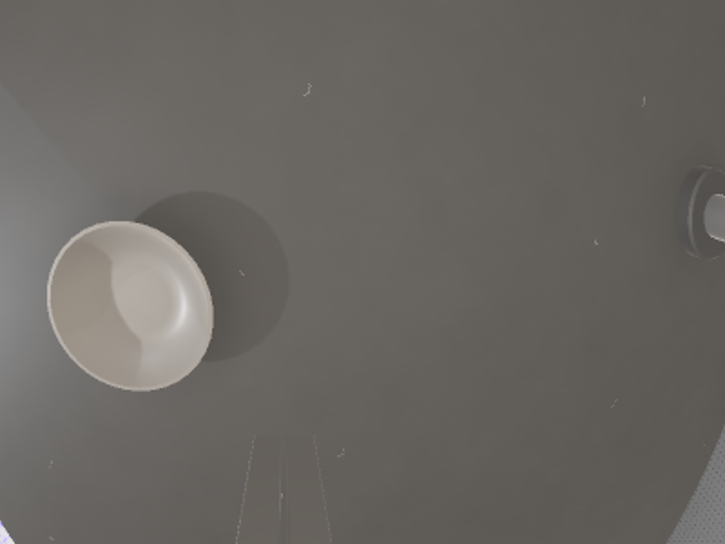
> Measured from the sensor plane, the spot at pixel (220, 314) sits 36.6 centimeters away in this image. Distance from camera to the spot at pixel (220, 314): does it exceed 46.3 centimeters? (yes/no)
no
